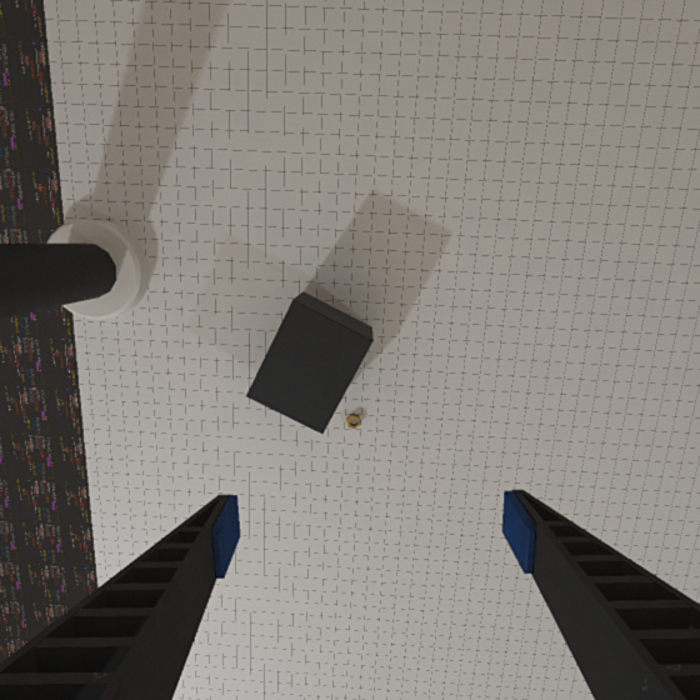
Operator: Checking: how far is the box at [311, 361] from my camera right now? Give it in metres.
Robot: 0.376
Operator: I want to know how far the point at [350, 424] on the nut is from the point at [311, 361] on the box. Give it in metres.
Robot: 0.104
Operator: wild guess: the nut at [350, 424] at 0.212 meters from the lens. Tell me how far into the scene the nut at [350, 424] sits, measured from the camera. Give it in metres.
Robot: 0.452
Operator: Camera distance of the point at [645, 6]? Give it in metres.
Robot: 0.367
